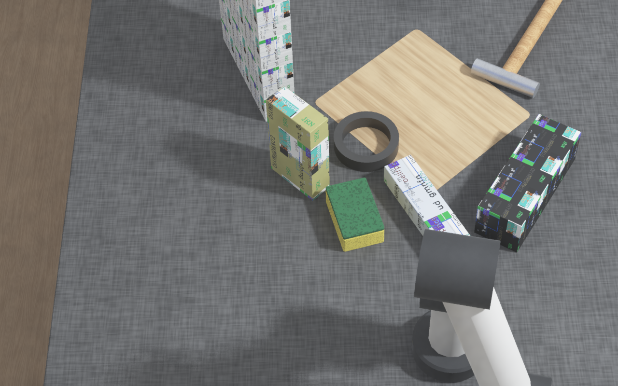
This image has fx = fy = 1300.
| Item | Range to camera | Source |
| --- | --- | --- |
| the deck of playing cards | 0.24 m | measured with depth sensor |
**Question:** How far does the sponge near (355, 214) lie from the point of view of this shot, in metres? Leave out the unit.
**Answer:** 1.93

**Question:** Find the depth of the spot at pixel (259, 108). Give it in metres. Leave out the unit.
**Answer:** 2.1

